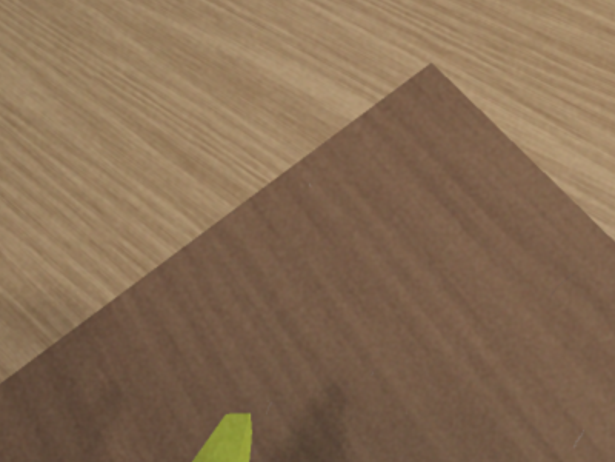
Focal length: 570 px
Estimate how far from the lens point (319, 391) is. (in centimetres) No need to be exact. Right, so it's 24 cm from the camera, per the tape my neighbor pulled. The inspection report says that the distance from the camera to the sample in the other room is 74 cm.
24
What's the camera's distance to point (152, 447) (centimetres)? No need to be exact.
25
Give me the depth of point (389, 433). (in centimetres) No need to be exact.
23
